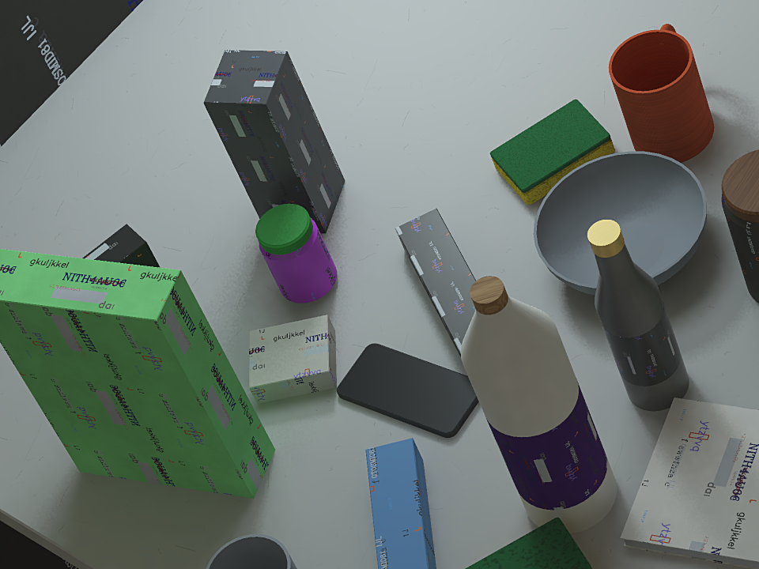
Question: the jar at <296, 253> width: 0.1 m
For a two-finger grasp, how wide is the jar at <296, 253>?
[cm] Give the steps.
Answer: True size ≈ 10.0 cm (given)
Answer: 10.0 cm
